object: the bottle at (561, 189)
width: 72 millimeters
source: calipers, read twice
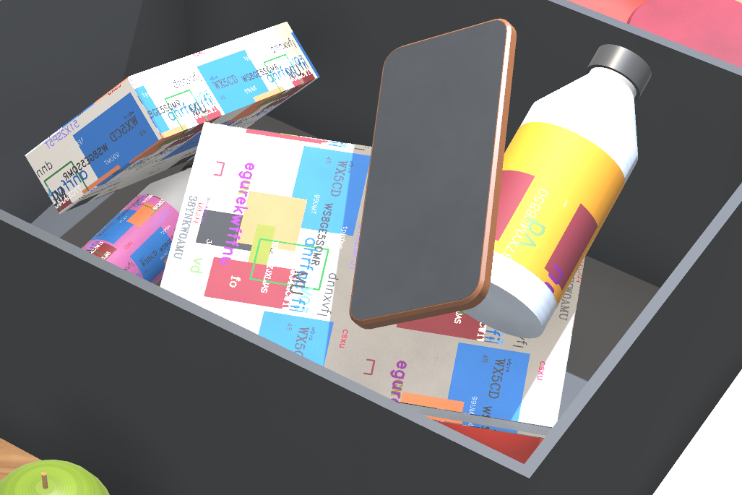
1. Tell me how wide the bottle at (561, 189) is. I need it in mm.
72 millimeters.
